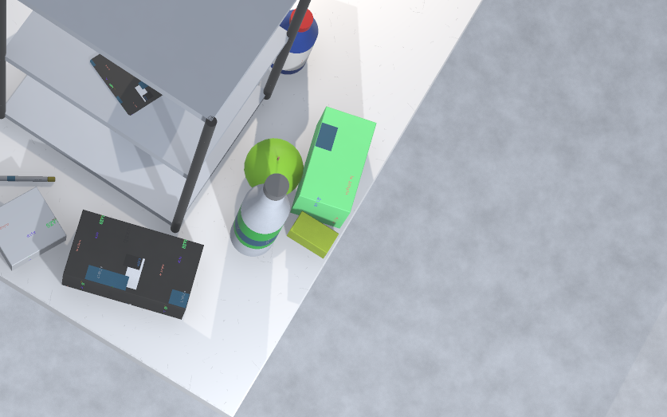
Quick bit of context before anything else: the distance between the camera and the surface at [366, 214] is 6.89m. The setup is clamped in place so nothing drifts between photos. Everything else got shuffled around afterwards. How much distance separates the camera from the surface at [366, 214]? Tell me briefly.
The camera is 6.89m from the surface at [366, 214].

